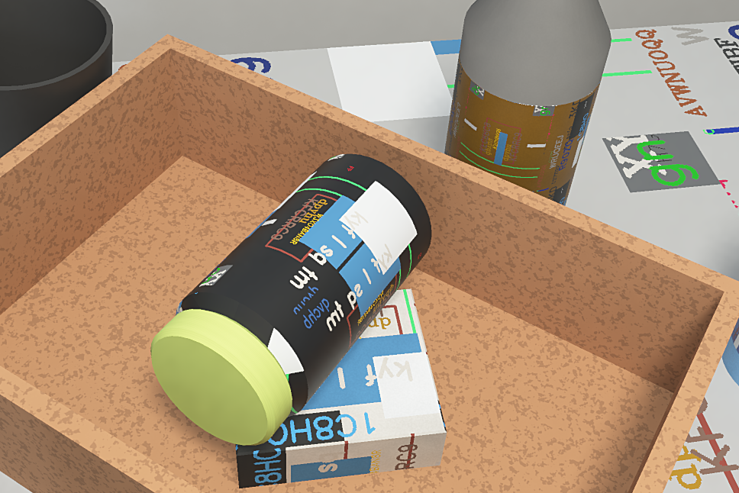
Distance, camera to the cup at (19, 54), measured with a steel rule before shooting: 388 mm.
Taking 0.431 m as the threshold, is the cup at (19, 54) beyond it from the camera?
no
